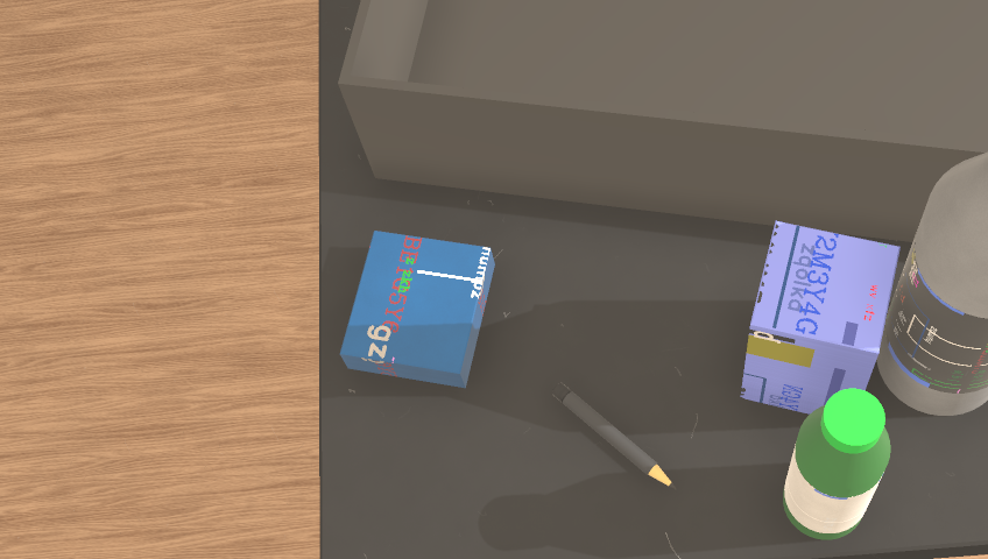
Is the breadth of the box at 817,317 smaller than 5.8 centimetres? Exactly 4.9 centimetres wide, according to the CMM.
Yes.

